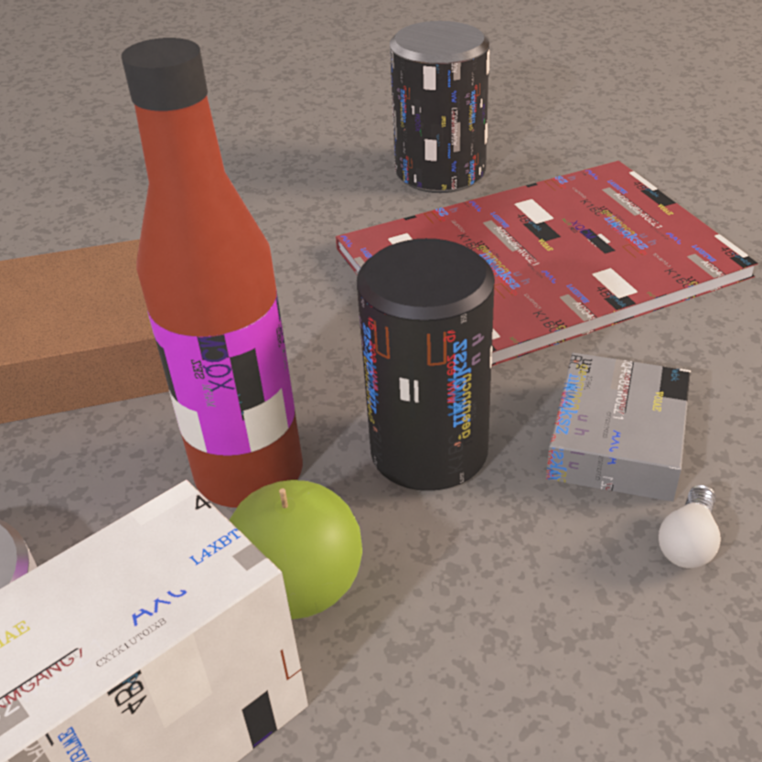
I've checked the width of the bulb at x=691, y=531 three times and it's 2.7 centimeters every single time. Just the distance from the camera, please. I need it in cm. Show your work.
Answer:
Actual size ~ 2.7 cm (from the question)
Opposite edges: (660, 526), (717, 526)
Size in pixels = 717 - 660 = 57 px
Focal length ~ 940 px
Distance from the camera = focal length * actual size / size in pixels = 940 * 2.7 / 57 = 44.5 cm
